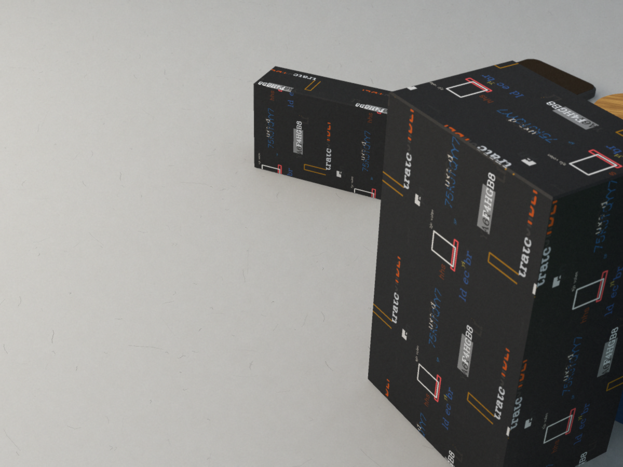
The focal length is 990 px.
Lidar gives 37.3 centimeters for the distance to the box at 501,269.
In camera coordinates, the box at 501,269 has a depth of 37.3 centimeters.
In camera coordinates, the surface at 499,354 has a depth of 38.9 centimeters.
